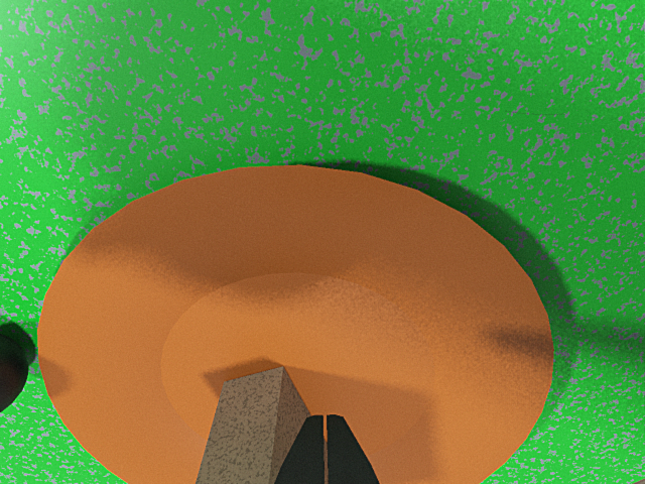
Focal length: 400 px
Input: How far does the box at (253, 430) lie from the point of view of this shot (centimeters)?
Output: Approx. 16.9 cm
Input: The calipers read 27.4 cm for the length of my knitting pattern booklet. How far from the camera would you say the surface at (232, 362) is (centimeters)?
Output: Approx. 19.5 cm
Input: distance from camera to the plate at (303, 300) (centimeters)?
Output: Approx. 17.7 cm
